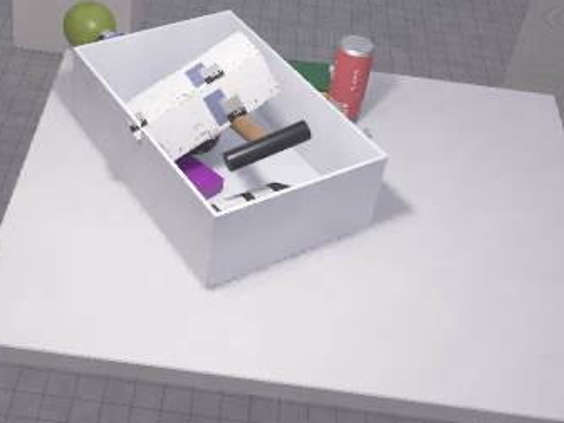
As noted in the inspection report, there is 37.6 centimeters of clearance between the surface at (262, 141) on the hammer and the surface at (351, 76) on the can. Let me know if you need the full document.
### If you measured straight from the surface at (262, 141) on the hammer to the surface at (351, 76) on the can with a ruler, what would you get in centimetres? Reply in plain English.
I get 37.6 centimeters.

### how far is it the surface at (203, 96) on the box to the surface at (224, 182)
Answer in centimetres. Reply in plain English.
I get 21 centimeters.

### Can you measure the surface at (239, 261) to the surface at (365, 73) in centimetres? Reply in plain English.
I get 51.1 centimeters.

